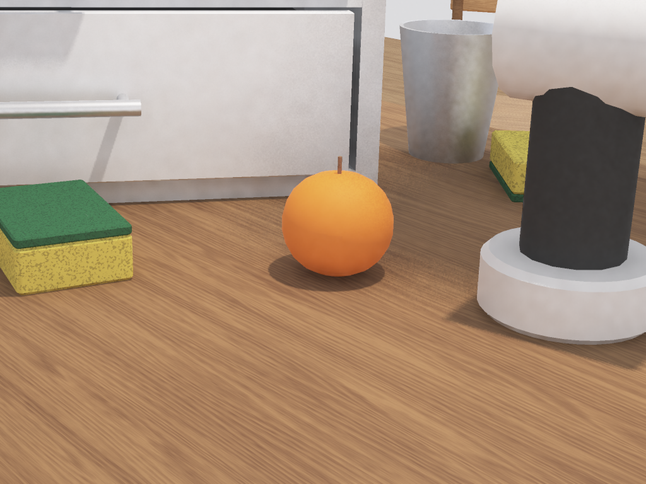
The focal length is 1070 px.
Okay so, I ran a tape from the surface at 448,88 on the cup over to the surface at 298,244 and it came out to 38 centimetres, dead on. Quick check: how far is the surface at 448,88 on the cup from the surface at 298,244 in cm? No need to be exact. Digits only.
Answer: 38
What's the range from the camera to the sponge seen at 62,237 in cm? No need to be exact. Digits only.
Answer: 75
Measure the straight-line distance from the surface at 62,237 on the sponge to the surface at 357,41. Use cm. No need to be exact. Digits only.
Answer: 36
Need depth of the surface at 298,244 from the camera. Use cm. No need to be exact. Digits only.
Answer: 77
